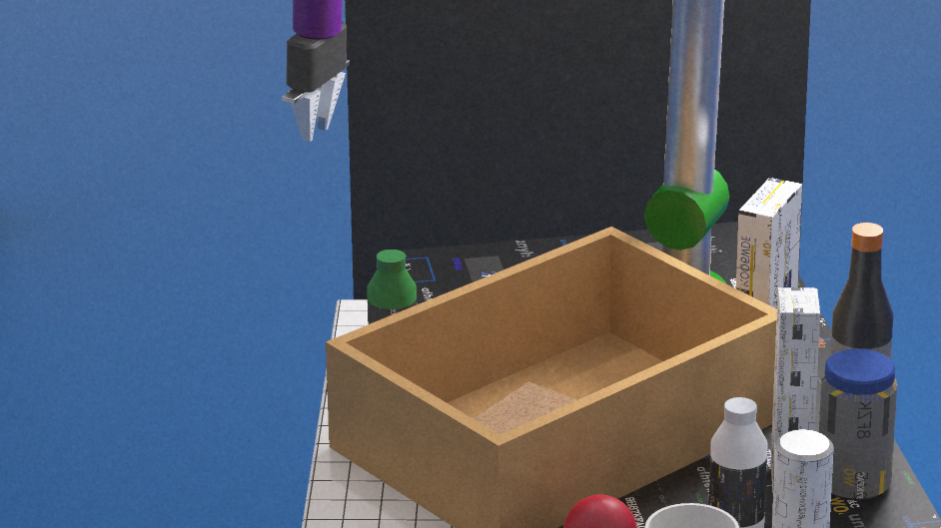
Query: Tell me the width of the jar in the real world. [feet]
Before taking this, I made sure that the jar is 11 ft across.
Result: 11 ft can't be right. It looks like about 0.2 ft.
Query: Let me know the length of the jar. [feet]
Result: 0.5 ft
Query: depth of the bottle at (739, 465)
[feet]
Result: 8.8 ft
